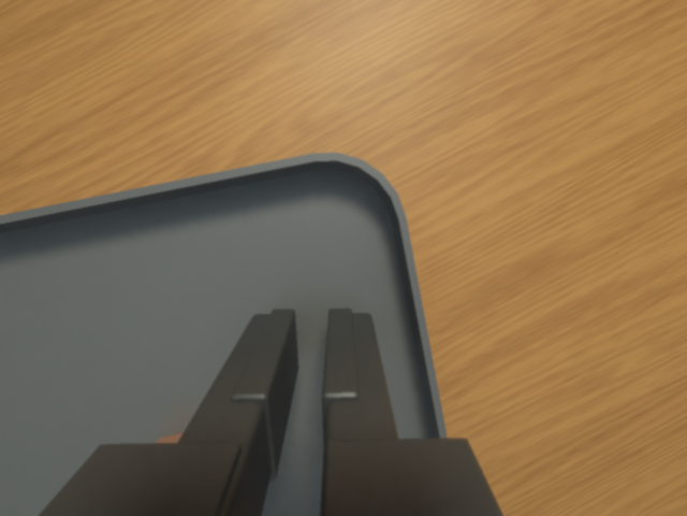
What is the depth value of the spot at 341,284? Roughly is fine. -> Its depth is about 11 cm.
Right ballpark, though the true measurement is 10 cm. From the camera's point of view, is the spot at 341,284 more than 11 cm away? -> No.
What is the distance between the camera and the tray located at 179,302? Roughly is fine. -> It's 10 cm away.
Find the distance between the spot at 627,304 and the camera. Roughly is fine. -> That's 11 cm.
